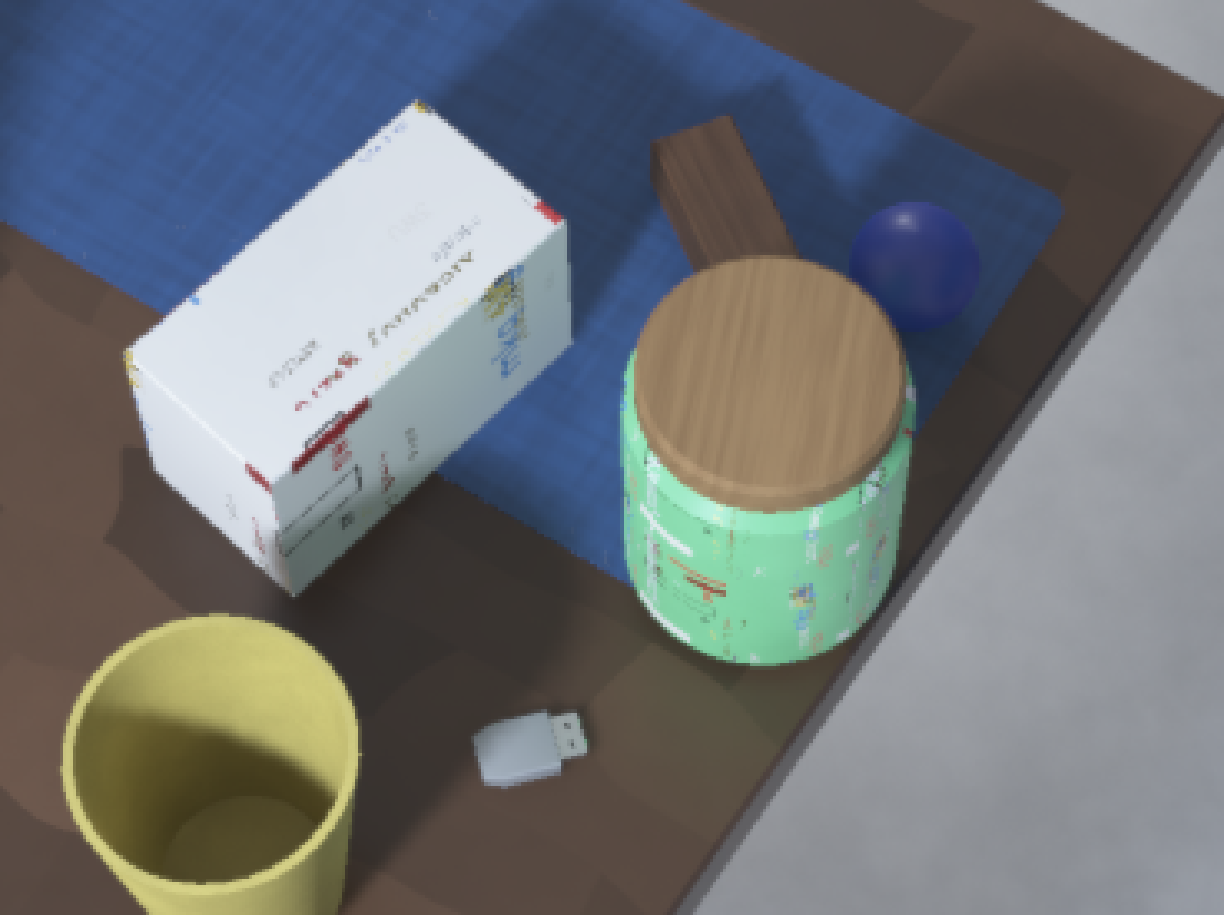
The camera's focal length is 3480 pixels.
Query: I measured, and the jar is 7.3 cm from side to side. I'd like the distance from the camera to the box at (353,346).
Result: 94.7 cm
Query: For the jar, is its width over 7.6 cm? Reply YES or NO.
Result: NO
